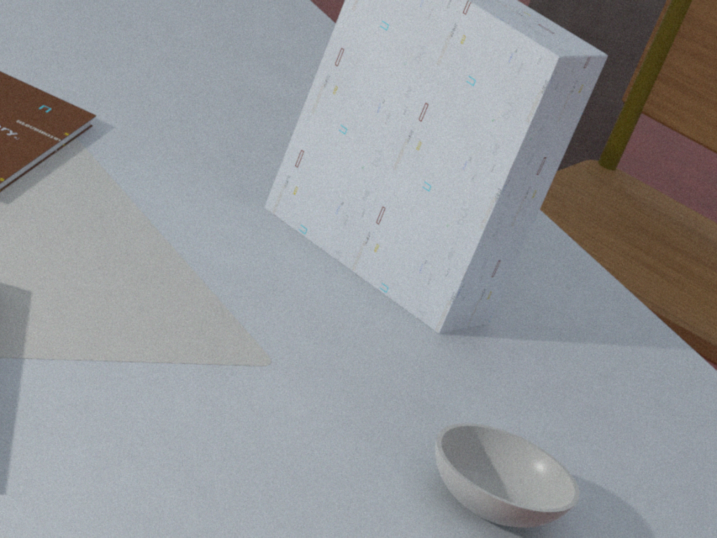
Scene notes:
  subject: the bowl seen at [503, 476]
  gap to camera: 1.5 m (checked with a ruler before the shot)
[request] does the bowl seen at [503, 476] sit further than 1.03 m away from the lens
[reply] yes
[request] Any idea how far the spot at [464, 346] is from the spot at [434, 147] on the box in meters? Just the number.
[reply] 0.15
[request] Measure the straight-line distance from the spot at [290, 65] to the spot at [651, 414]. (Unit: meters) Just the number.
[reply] 0.6
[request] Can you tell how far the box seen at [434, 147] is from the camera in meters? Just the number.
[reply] 1.67
